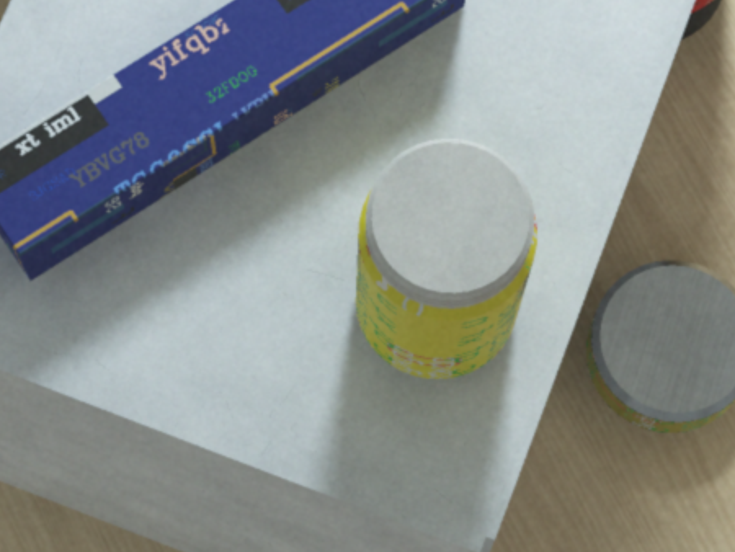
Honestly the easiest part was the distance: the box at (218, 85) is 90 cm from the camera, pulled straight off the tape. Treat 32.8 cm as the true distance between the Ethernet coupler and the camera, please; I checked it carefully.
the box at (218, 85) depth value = 90 cm.
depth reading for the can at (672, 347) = 119.9 cm.
